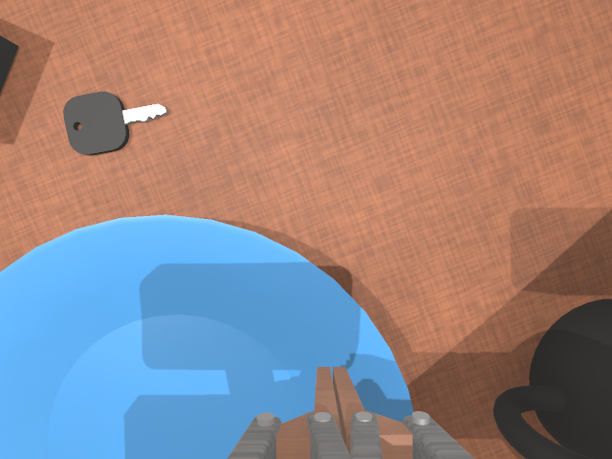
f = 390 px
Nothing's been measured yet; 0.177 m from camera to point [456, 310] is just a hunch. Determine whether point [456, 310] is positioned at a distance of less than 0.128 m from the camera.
no
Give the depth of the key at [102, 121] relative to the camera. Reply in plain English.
Close to 0.184 m.
